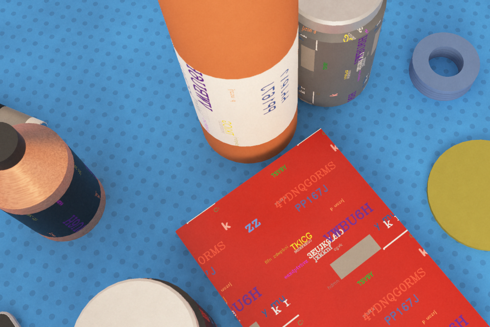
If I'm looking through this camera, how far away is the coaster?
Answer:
53.2 centimetres
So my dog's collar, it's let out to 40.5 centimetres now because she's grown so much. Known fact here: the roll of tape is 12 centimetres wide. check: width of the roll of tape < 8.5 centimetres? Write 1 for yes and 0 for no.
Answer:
0
